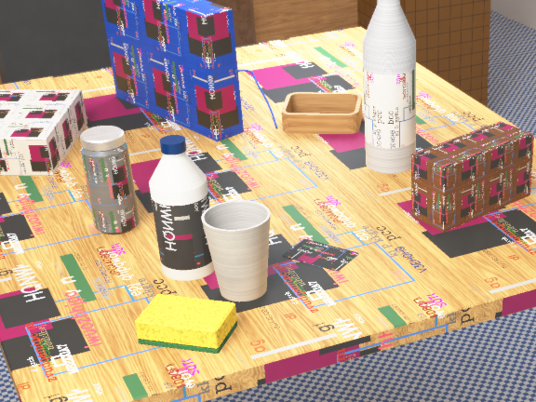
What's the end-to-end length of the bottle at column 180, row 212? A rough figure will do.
roughly 0.2m

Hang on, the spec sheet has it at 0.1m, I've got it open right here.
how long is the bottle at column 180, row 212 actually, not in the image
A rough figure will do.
0.1m

